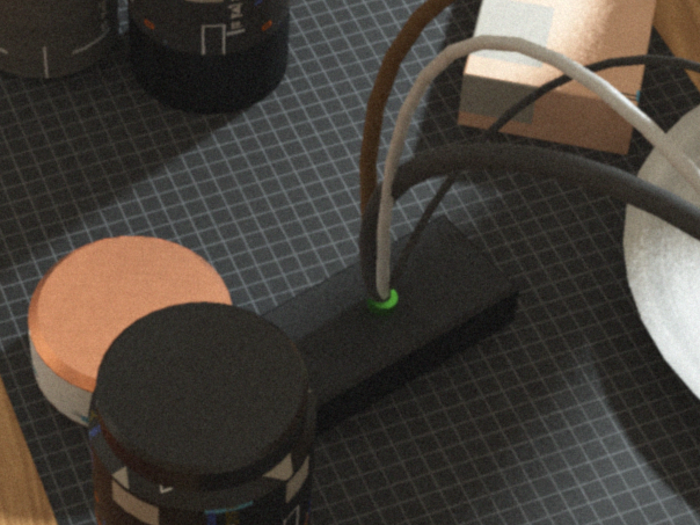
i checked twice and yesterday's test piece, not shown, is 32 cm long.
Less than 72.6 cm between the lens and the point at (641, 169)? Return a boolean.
false

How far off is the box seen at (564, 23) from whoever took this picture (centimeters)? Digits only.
105.8

